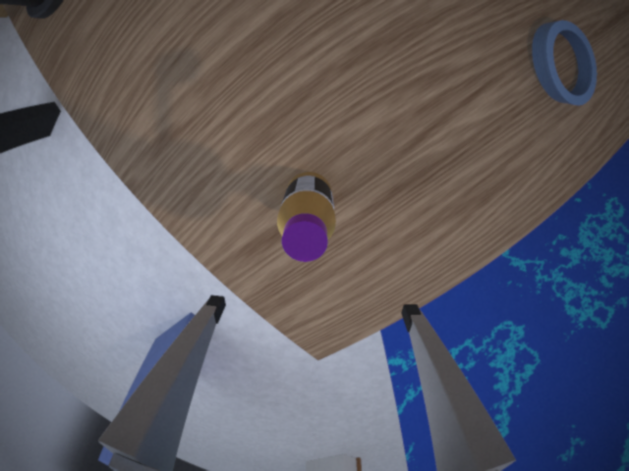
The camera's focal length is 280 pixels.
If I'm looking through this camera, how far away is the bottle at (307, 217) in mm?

approximately 177 mm

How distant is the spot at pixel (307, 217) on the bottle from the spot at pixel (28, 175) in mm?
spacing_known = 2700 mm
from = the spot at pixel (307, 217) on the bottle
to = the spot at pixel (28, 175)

2700 mm

